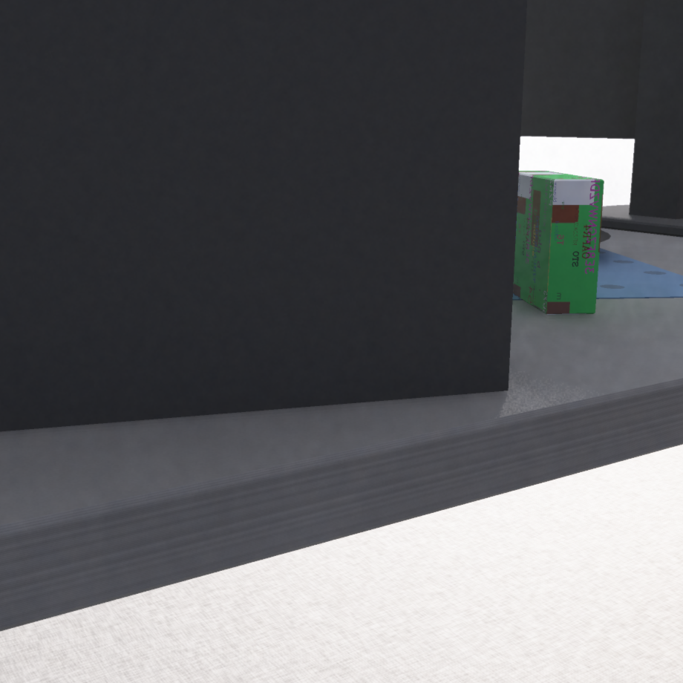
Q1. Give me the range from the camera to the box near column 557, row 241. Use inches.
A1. about 20in

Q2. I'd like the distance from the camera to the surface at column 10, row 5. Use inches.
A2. about 11in

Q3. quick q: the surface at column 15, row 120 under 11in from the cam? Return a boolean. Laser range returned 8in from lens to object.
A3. true

